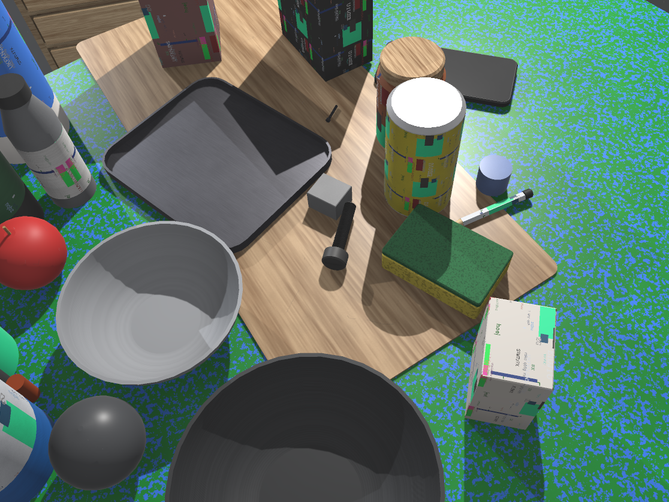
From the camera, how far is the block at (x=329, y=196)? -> The camera is 0.584 meters from the block at (x=329, y=196).
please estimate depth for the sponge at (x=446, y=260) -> The camera is 0.531 meters from the sponge at (x=446, y=260).
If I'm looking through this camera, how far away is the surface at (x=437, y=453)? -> 0.421 meters or so.
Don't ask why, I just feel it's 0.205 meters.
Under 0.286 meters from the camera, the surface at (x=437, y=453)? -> Nope
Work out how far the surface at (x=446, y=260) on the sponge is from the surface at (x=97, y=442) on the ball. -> That's roughly 0.306 meters.
